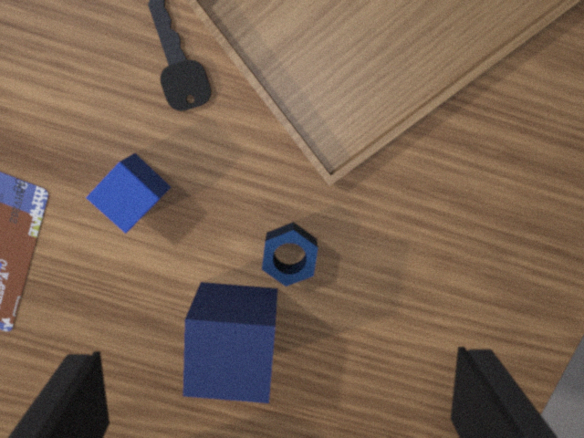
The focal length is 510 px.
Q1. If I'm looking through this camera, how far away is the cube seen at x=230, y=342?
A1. Approx. 230 mm

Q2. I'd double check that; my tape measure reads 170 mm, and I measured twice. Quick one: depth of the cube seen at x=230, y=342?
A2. 170 mm

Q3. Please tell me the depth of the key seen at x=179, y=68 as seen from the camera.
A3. Approx. 171 mm

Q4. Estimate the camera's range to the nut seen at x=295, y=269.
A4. Approx. 188 mm

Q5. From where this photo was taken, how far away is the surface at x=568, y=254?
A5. Approx. 192 mm

